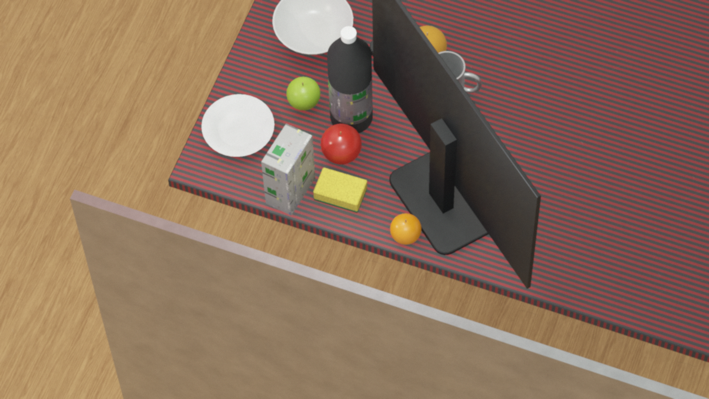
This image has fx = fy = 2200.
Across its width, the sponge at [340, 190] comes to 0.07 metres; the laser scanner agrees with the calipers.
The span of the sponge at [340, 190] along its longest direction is 0.1 metres.
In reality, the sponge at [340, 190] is 0.07 metres wide.
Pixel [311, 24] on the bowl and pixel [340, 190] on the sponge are 0.43 metres apart.
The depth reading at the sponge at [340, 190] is 4.48 metres.
